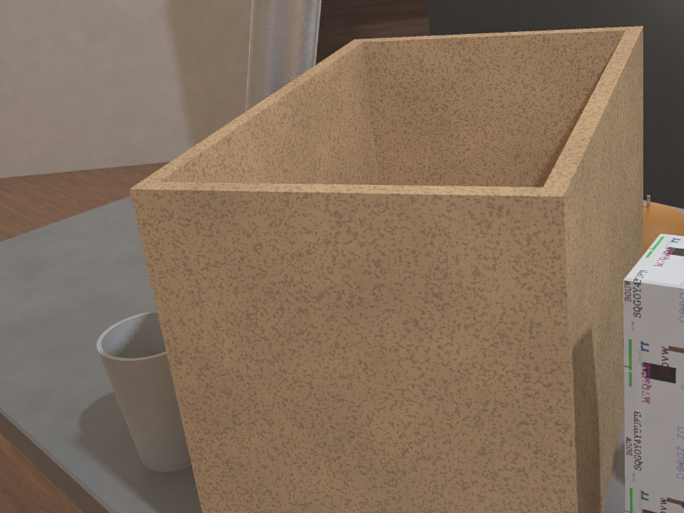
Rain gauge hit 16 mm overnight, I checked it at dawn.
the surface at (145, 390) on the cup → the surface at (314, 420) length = 159 mm
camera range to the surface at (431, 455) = 458 mm
